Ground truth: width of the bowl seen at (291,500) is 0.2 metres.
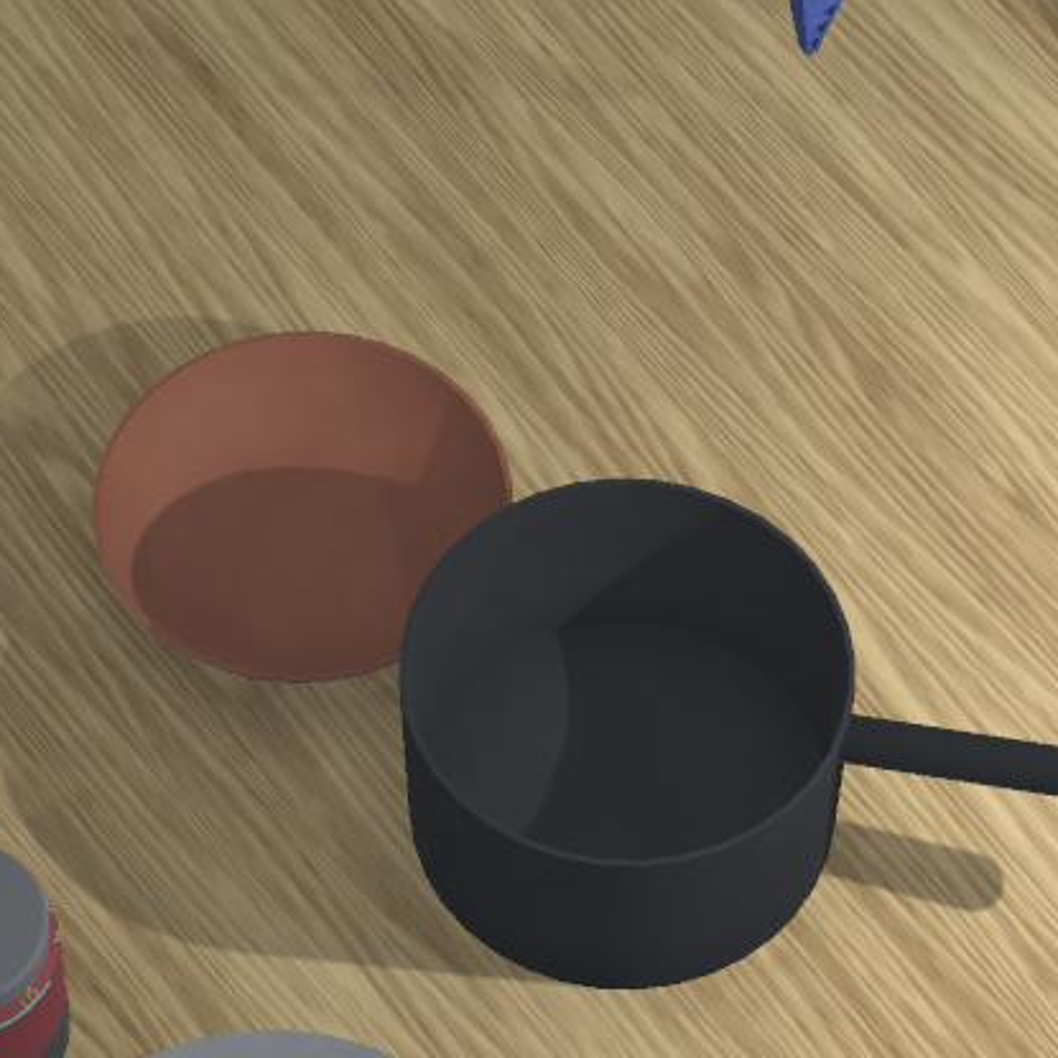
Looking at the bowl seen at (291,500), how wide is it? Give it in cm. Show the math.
Actual size = 20.0 cm (from the question)
So the width is 20.0 cm.
